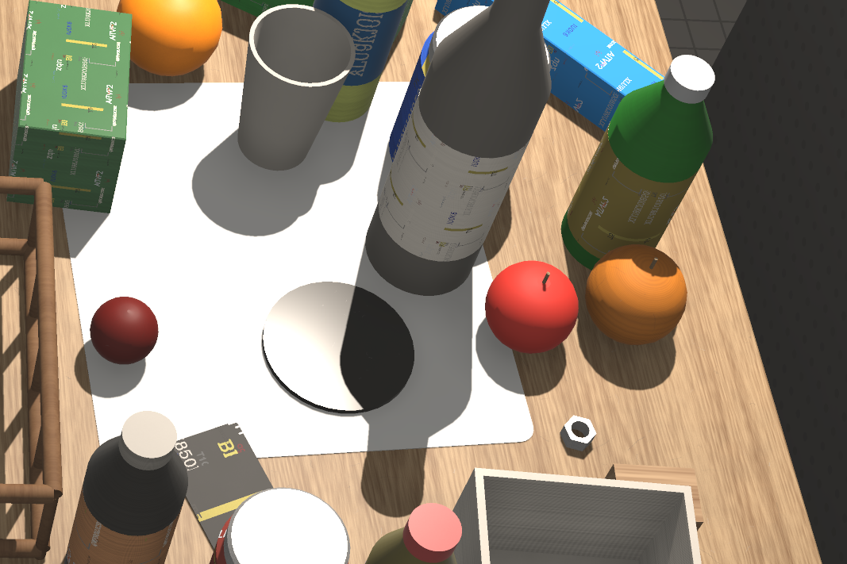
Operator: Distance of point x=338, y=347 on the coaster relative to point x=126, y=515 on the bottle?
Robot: 0.27 m.
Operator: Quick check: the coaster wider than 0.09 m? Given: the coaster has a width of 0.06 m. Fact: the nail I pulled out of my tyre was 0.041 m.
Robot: No.
